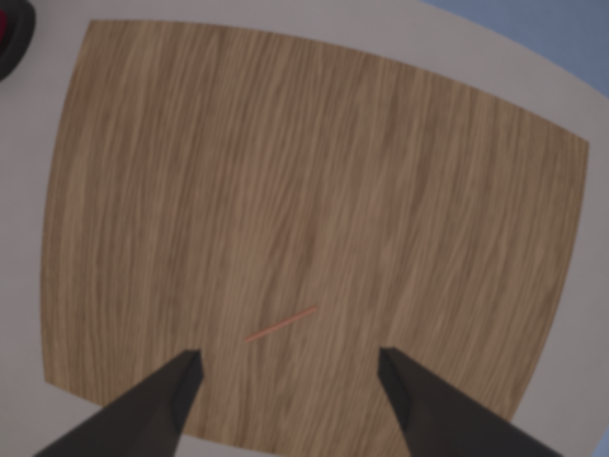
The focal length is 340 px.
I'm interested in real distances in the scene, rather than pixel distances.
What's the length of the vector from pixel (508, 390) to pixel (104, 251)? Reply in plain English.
Going straight from pixel (508, 390) to pixel (104, 251) covers 356 mm.
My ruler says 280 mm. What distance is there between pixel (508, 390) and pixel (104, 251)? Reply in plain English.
The segment joining pixel (508, 390) and pixel (104, 251) has a length of 280 mm.
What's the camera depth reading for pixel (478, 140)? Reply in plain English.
Relative to the camera, pixel (478, 140) sits at a depth of 177 mm.
